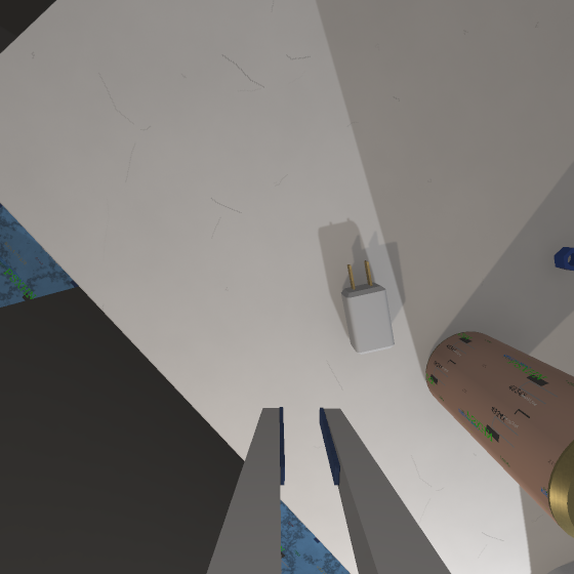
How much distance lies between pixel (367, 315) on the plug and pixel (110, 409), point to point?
63.8 centimeters.
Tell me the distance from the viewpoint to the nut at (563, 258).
23.1 centimeters.
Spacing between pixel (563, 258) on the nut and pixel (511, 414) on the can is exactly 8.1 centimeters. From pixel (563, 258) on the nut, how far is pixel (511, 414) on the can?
8.1 centimeters.
